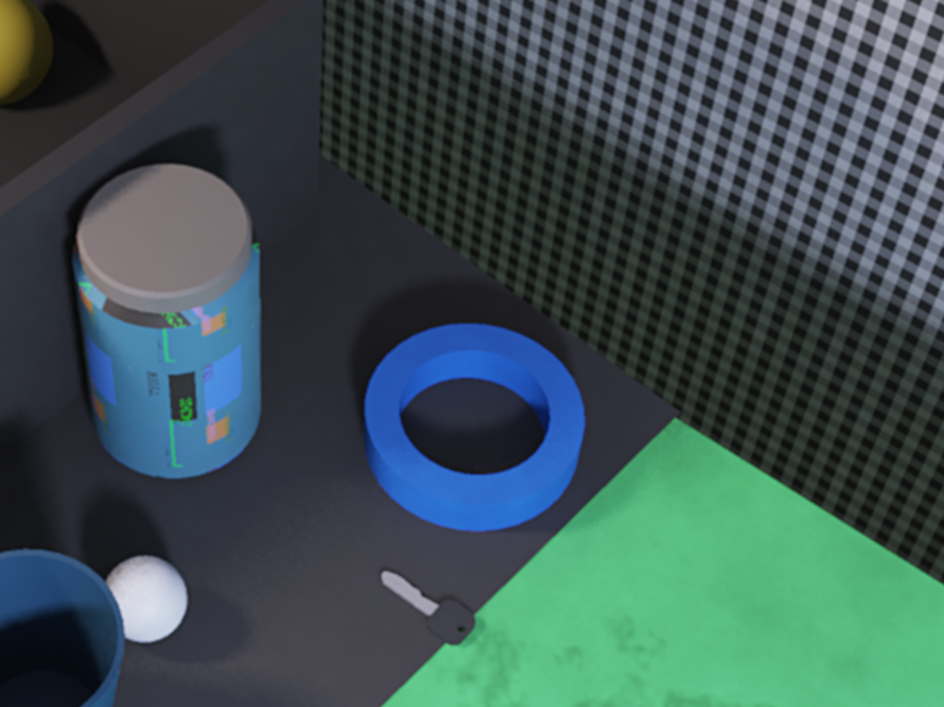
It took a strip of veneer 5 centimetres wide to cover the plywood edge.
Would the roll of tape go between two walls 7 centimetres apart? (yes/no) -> No.
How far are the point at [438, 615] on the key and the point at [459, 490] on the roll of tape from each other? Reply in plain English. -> That's roughly 6.2 centimetres.
